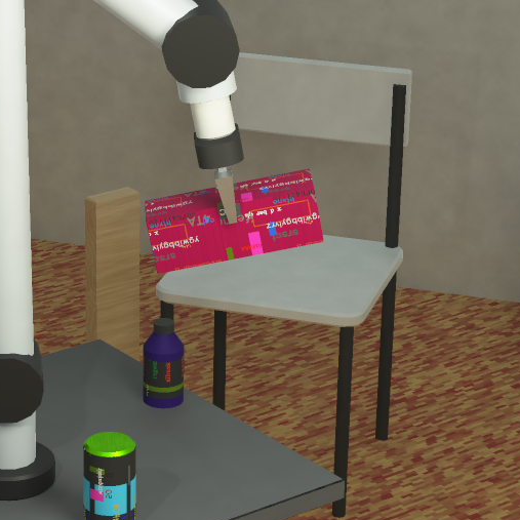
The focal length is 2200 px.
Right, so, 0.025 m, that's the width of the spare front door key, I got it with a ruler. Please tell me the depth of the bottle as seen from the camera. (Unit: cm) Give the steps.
Physical size ≈ 5.7 cm
Edge pixels: (143, 363), (183, 363)
Size in the image = 183 − 143 = 40 px
Depth = focal length × physical size ÷ size in the image = 2200 × 5.7 ÷ 40 = 313.5 cm
